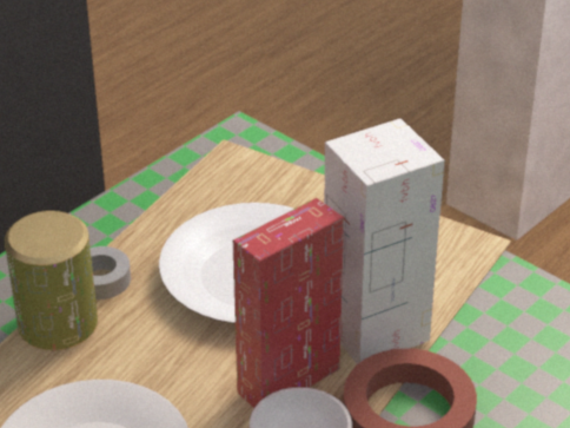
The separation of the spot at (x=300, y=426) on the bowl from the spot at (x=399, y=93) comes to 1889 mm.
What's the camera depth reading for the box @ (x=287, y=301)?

About 1220 mm

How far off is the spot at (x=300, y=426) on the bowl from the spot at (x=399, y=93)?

1889 mm

